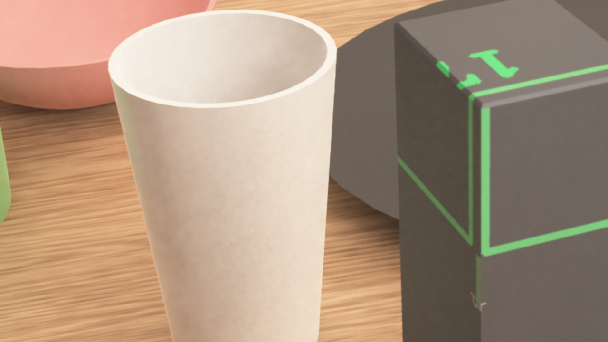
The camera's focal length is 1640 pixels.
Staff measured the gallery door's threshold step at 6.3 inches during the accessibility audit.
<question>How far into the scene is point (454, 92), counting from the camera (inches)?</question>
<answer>14 inches.</answer>
